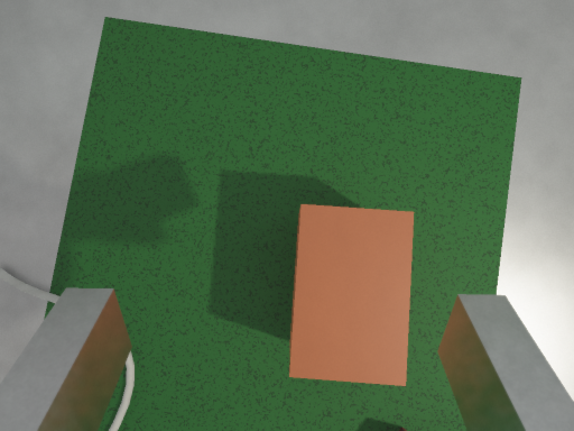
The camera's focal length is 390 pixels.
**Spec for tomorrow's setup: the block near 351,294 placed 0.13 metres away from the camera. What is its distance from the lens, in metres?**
0.18 metres

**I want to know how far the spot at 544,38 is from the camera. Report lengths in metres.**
0.257 metres

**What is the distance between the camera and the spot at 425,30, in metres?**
0.258 metres

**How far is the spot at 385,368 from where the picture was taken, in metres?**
0.178 metres

